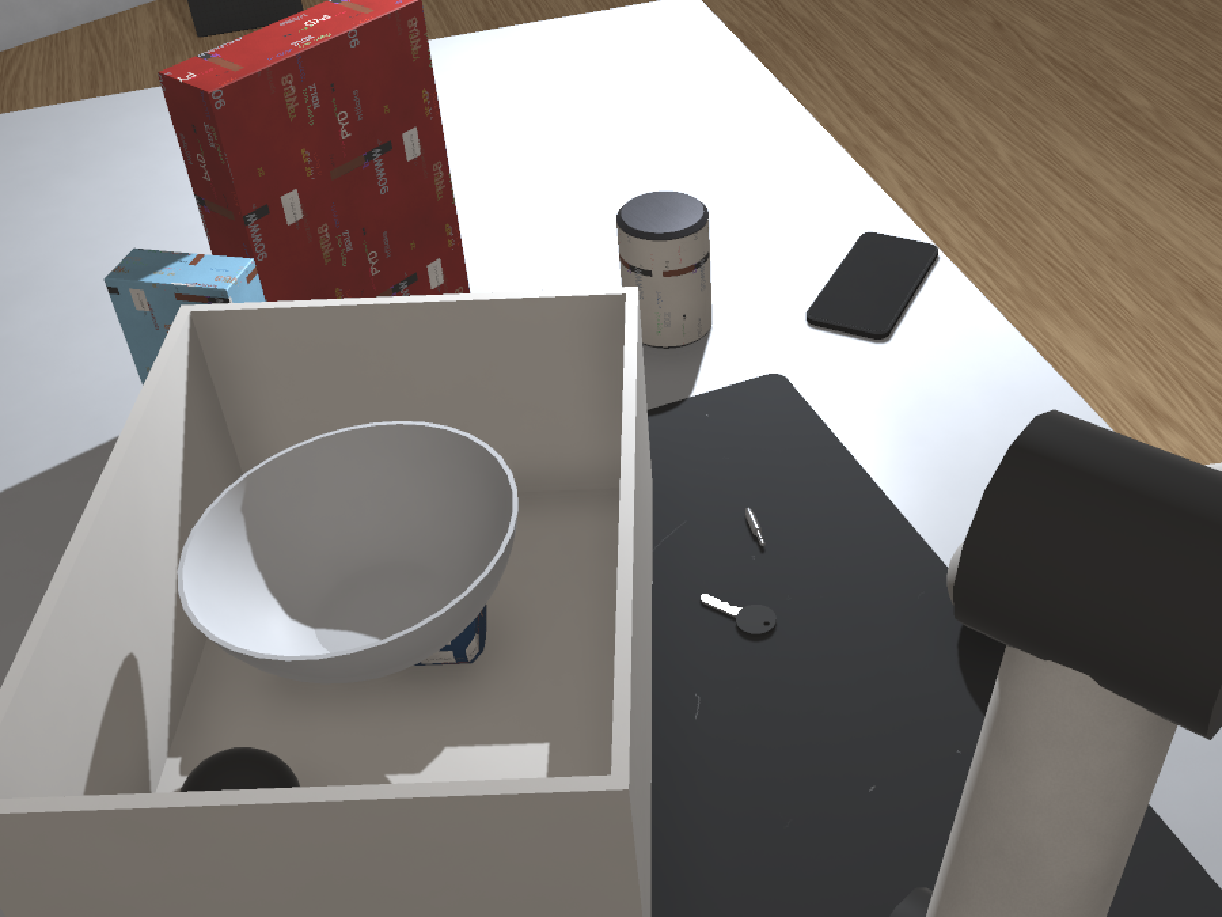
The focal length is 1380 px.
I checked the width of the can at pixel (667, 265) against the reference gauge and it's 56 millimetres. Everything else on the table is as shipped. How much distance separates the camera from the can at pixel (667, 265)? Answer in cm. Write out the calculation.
Real span ≈ 5.6 cm (your figure)
Opposite edges: (621, 273), (709, 266)
Span in the image = √((709 − 621)² + (273 − 266)²) = 88 px
Depth = focal length × real span / span in the image = 1380 × 5.6 / 88 = 87.8 cm
